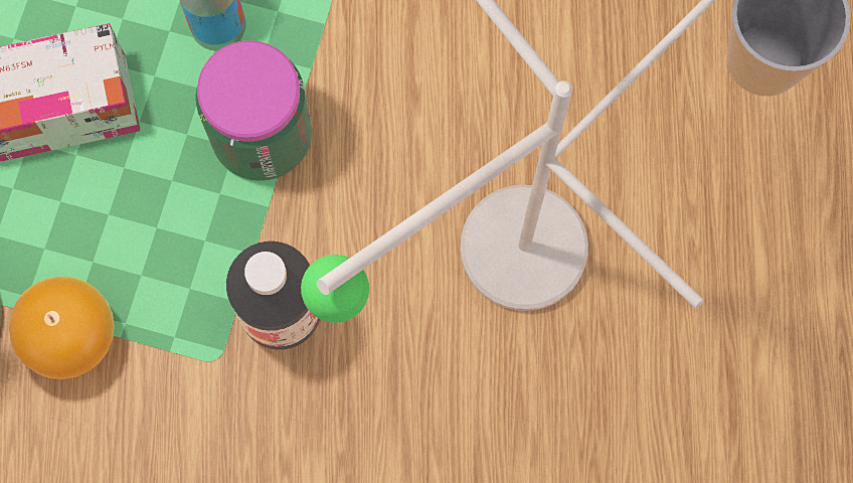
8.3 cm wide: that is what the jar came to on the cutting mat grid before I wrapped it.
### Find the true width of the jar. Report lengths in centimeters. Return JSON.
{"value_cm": 8.3}

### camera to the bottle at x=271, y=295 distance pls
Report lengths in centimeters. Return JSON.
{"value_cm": 126.8}

